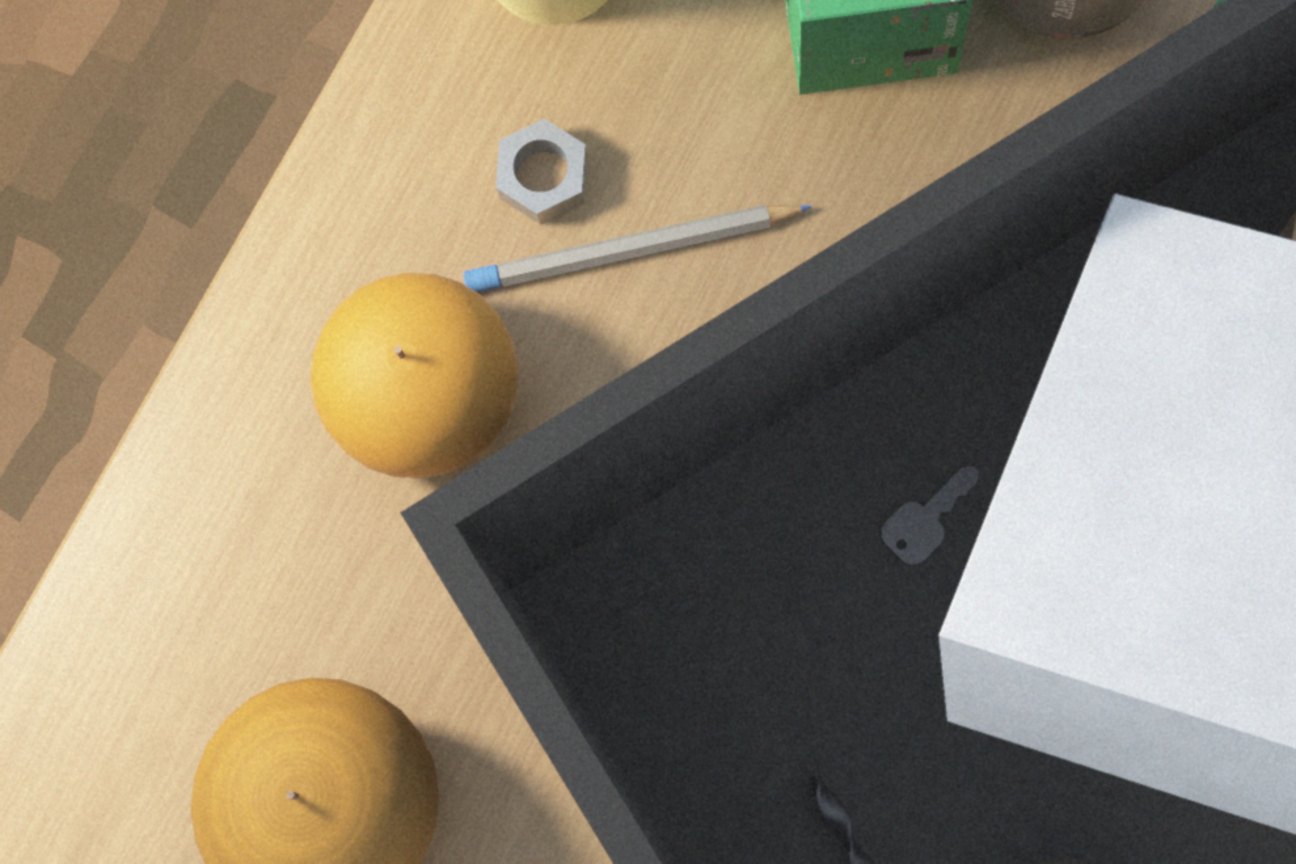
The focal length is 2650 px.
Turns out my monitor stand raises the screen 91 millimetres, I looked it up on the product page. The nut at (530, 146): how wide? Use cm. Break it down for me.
Distance from the camera ≈ 98.9 cm
Endpoints: (498, 192), (586, 150)
Size in pixels = √((586 − 498)² + (192 − 150)²) = 98 px
Physical size = distance from the camera × size in pixels / focal length = 98.9 × 98 / 2650 = 3.7 cm
